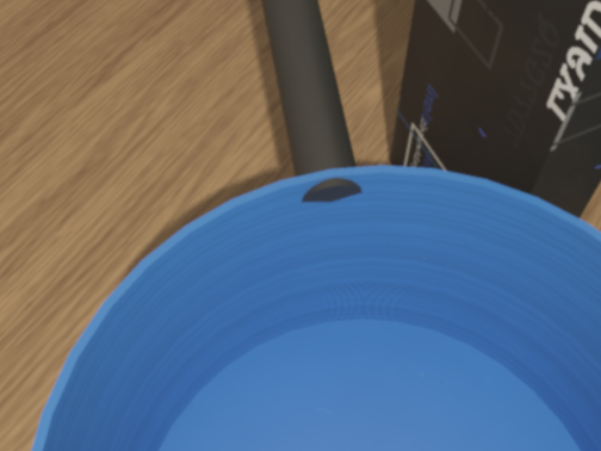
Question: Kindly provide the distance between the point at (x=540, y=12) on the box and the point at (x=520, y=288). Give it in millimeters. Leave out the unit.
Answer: 105

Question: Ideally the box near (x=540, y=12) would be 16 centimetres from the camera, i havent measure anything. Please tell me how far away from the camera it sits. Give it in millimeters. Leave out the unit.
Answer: 225

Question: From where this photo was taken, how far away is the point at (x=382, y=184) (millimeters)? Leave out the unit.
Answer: 254

